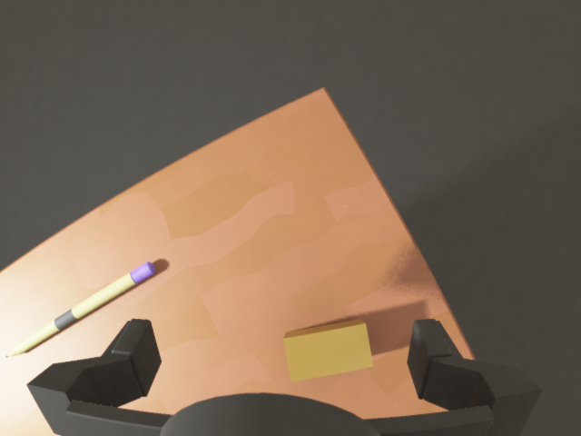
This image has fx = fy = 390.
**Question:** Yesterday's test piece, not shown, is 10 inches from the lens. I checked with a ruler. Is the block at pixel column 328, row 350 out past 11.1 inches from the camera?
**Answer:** No

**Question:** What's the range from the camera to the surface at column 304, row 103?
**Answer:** About 9.5 inches

